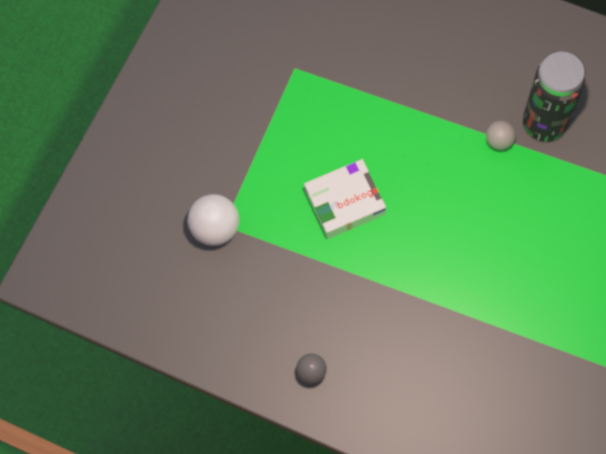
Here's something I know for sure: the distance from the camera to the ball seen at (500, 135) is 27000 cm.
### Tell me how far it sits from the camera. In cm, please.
I think there's been a mix-up: it looks like 148 cm, not 27000 cm.

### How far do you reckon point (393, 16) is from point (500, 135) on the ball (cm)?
25 cm or so.

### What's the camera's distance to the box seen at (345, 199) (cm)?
Somewhere near 148 cm.

